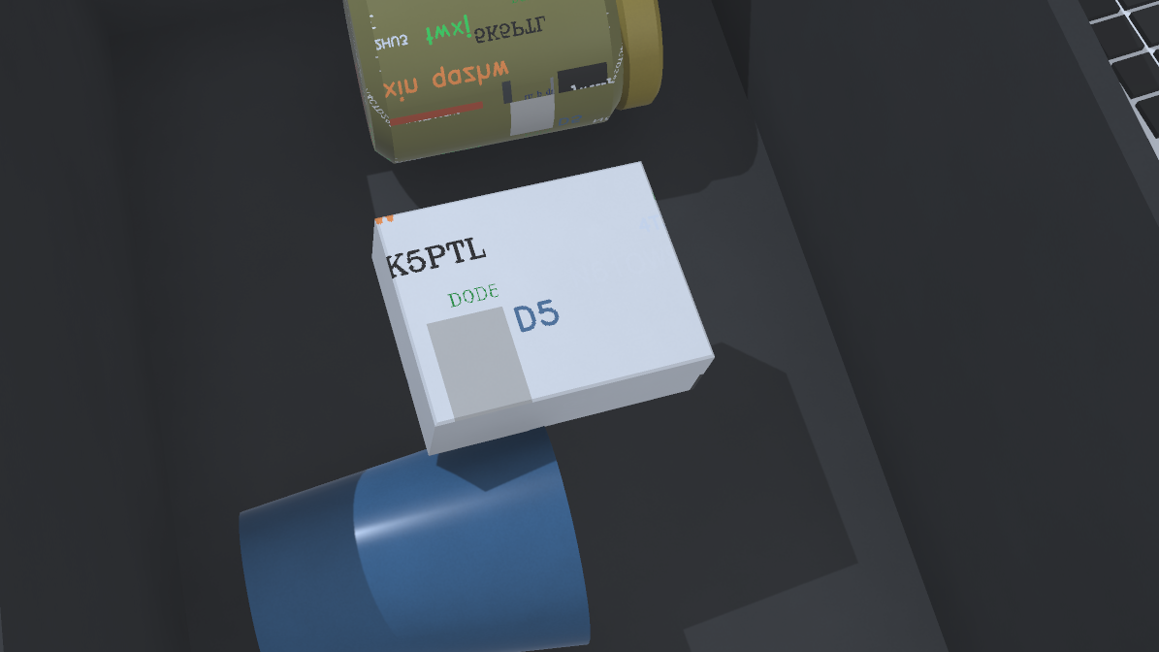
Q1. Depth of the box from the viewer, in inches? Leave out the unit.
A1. 17.1

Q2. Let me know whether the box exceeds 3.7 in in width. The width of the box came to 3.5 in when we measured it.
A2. No.

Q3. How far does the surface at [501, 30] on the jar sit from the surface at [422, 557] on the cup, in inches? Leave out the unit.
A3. 7.3

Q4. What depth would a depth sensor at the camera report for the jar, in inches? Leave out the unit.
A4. 19.7

